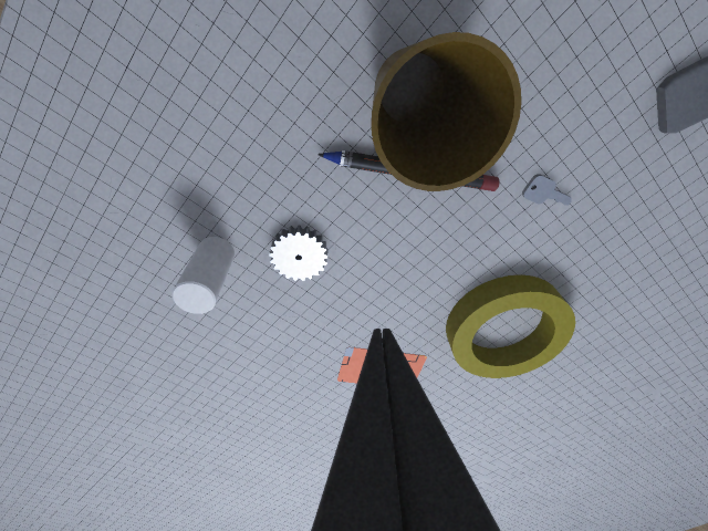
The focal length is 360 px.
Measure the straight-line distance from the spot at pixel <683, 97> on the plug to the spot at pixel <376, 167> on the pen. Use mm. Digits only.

201

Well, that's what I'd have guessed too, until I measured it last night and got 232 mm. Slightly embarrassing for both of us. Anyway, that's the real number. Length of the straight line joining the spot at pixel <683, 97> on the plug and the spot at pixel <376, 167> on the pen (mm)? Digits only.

232

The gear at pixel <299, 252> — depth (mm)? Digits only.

326

